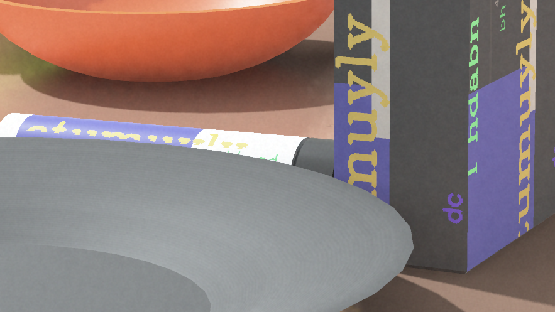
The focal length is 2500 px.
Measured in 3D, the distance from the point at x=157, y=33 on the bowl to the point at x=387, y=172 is 16.6 centimetres.
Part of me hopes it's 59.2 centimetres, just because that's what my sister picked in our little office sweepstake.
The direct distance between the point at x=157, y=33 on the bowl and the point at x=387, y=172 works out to 16.6 centimetres.
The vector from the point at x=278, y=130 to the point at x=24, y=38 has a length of 8.7 centimetres.
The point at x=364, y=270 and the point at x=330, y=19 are 33.7 centimetres apart.
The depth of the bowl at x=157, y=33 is 63.7 centimetres.
